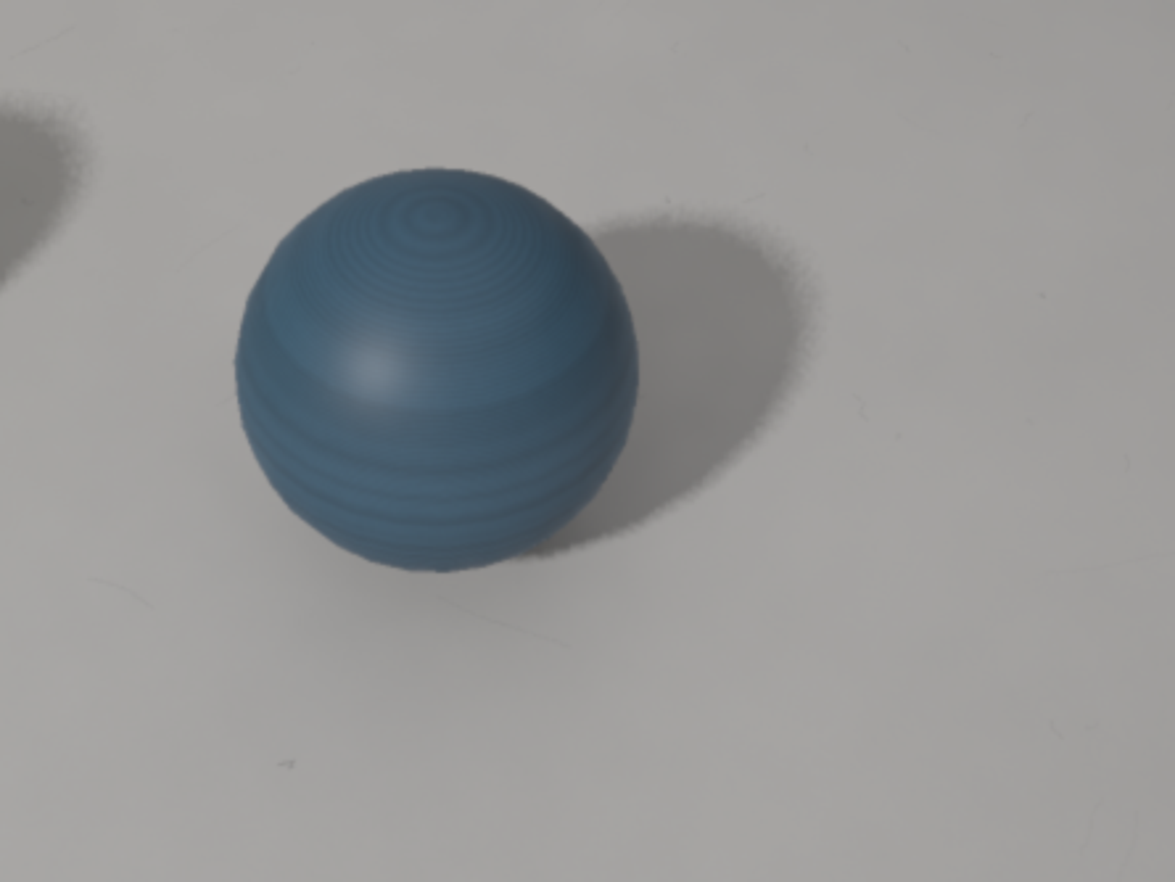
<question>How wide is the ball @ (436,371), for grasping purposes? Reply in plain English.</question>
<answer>5.3 cm</answer>
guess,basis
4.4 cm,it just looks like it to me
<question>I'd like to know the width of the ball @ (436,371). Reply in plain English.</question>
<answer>I'd estimate 5.3 cm.</answer>
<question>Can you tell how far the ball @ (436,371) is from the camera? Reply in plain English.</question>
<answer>It's about 17.6 cm away.</answer>
